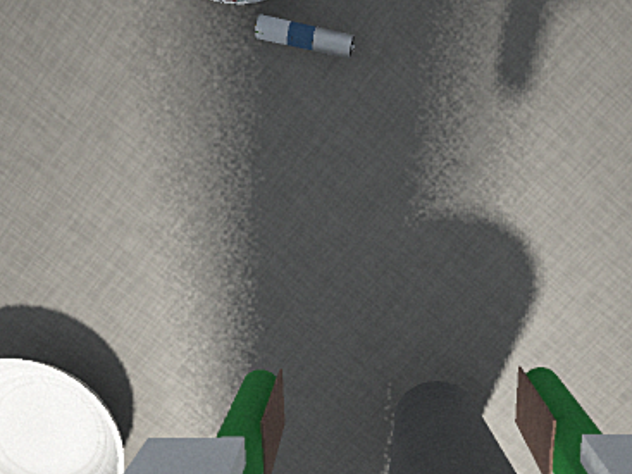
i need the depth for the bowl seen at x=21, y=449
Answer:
31.7 centimetres
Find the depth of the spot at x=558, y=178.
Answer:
26.4 centimetres
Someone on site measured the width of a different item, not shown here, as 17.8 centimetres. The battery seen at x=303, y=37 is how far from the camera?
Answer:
25.4 centimetres
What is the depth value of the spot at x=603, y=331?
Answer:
27.7 centimetres
